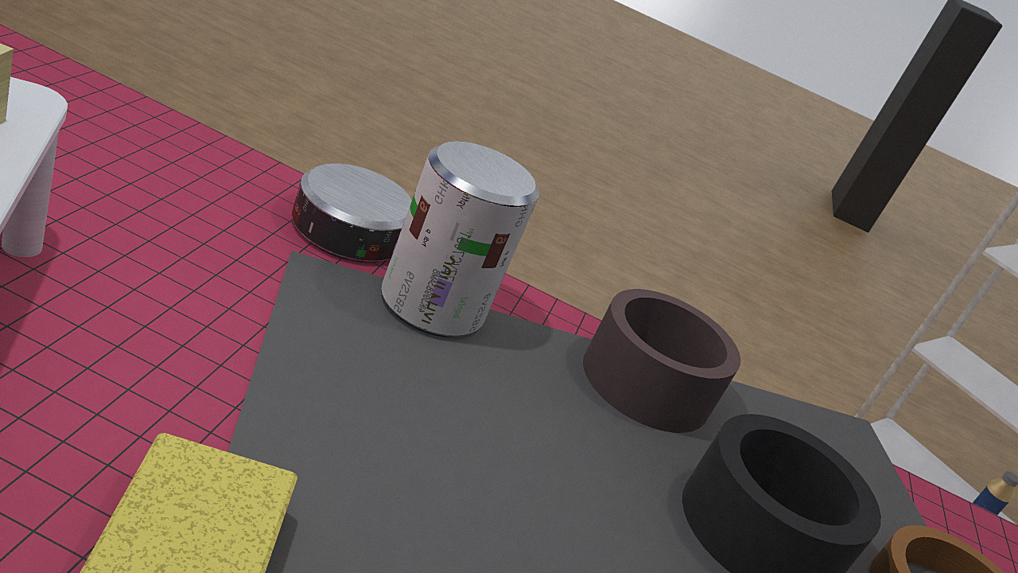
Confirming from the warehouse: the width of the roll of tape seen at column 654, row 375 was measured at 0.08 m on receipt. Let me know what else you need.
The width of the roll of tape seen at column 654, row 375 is 0.08 m.
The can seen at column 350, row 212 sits 0.56 m from the camera.
